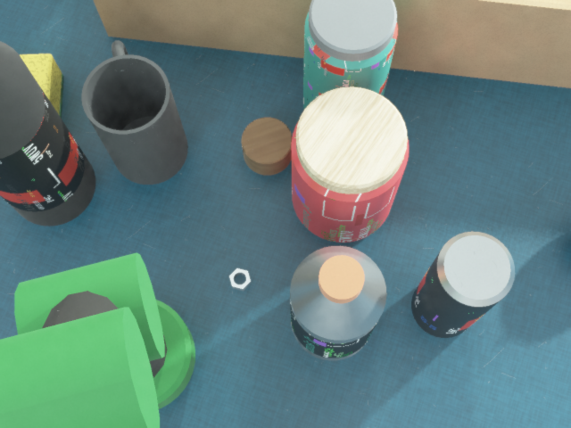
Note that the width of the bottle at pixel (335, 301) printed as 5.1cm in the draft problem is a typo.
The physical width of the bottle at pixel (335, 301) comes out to 6.7cm.
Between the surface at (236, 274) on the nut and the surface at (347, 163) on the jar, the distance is 16cm.
